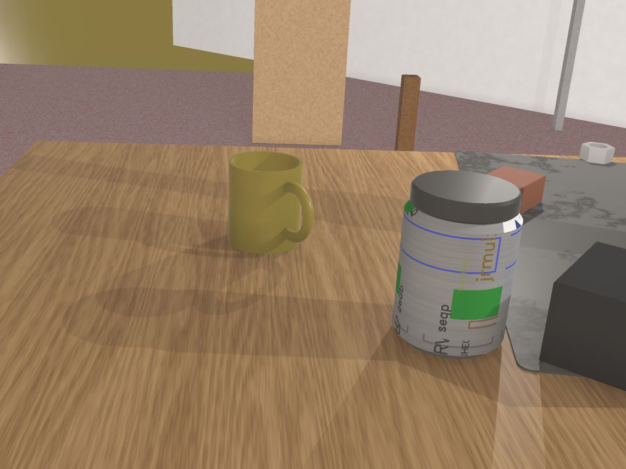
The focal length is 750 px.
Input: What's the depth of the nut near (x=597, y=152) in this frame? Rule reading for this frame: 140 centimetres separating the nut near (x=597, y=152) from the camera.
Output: 140 centimetres
